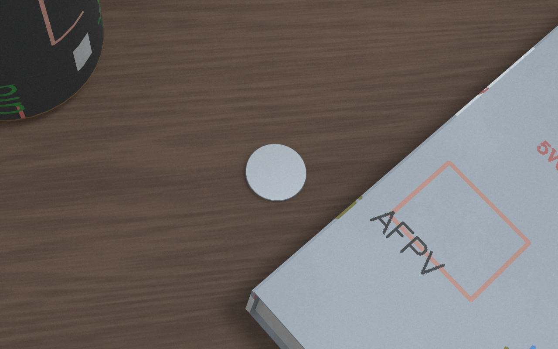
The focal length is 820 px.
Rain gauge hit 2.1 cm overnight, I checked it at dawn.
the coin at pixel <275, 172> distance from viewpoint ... 28.6 cm
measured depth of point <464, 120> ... 27.2 cm
